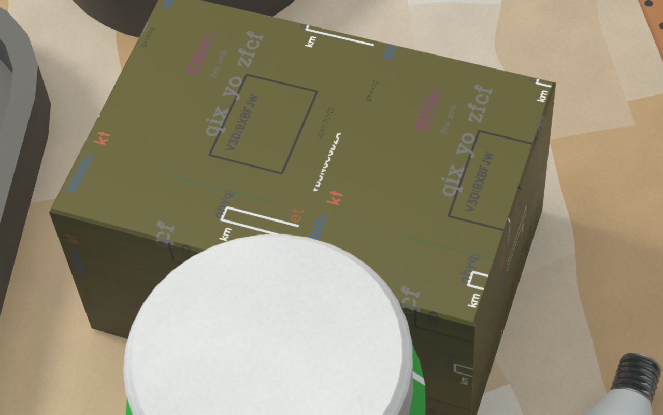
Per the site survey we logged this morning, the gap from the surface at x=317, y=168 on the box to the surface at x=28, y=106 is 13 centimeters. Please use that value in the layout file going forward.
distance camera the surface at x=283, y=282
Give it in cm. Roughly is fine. 35 centimeters
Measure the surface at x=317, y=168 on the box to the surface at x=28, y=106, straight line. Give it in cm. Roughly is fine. 13 centimeters
